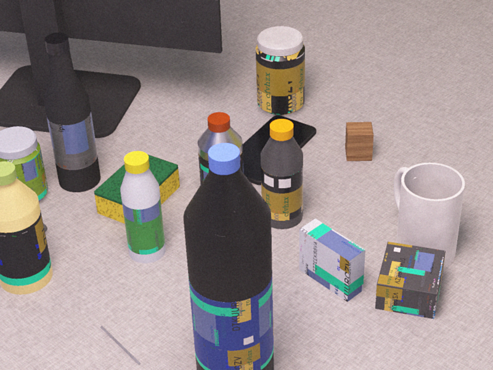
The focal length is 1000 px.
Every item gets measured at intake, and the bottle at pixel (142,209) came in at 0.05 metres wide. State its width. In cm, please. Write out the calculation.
Real span ≈ 5.0 cm (as stated)
No estimate is needed, so the answer is 5.0 cm.
